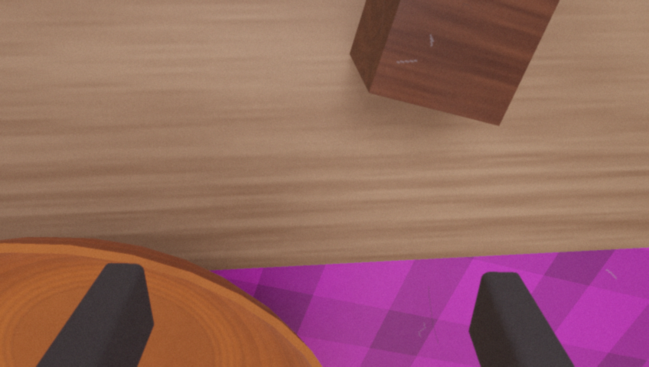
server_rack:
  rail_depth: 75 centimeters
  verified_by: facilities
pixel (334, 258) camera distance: 20.4 centimeters
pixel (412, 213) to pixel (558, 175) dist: 5.8 centimeters
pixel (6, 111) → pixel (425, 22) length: 13.4 centimeters
